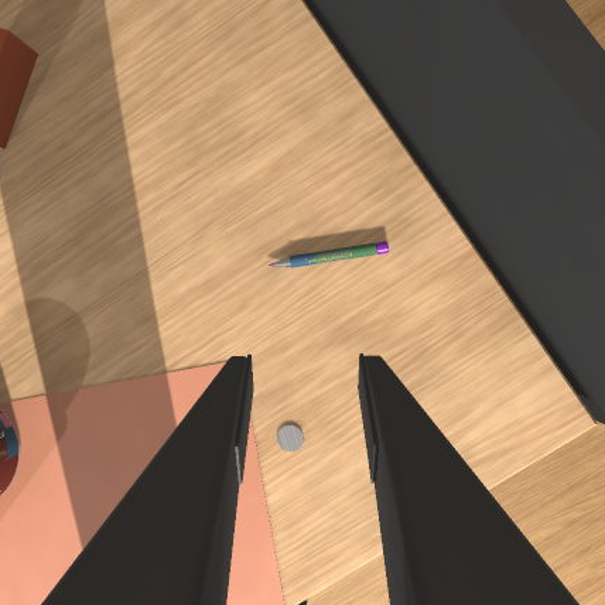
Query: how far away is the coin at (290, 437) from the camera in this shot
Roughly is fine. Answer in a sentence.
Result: The z-distance from the camera to the coin at (290, 437) is 0.39 m.
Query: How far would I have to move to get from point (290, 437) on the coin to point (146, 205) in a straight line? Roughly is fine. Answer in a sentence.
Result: A straight line from point (290, 437) on the coin to point (146, 205) would be 0.21 m long.
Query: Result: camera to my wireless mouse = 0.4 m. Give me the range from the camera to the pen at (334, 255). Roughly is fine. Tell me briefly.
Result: The depth of the pen at (334, 255) is 0.38 m.
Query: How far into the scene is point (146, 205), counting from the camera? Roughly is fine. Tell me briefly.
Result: The camera is separated from point (146, 205) by 0.41 m.
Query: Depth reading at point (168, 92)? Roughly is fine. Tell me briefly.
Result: The distance between the lens and point (168, 92) is 0.4 m.
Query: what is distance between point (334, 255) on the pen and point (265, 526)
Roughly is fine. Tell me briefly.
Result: Point (334, 255) on the pen and point (265, 526) are 0.21 m apart.
